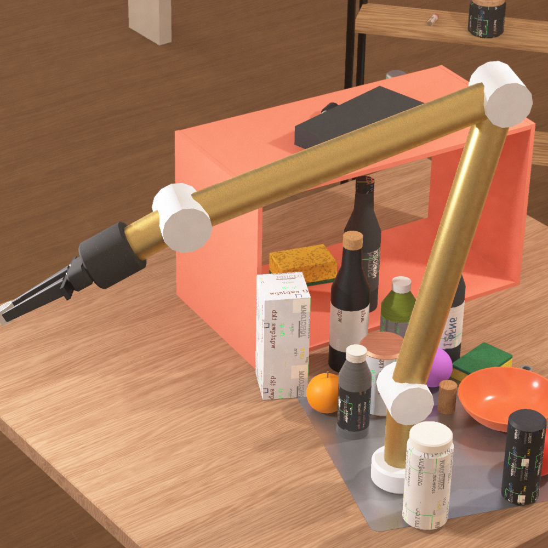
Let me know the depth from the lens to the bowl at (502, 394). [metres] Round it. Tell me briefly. The camera depth at the bowl at (502, 394) is 2.9 meters.
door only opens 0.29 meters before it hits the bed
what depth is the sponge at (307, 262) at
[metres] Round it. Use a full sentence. Relative to the camera, the sponge at (307, 262) sits at a depth of 3.1 meters.
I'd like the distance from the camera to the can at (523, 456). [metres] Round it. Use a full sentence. Measured from the camera, the can at (523, 456) is 2.6 meters away.
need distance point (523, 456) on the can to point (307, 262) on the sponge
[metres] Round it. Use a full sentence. The straight-line distance between point (523, 456) on the can and point (307, 262) on the sponge is 0.7 meters.
